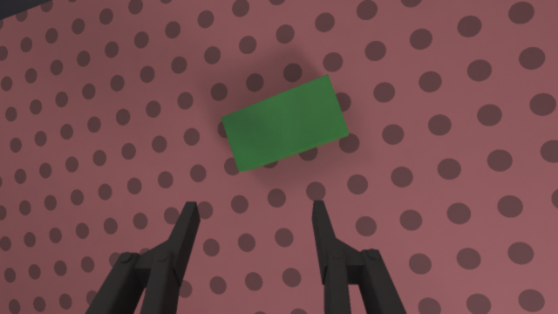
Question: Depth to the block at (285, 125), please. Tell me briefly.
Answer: Approximately 18.7 cm.

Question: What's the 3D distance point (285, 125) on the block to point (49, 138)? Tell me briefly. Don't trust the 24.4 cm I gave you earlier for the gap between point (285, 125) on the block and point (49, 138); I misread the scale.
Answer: Straight line: 23.6 cm.

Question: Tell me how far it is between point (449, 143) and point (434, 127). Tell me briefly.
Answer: Around 1.5 cm.

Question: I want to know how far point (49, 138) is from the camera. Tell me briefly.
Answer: 25.9 cm from the camera.

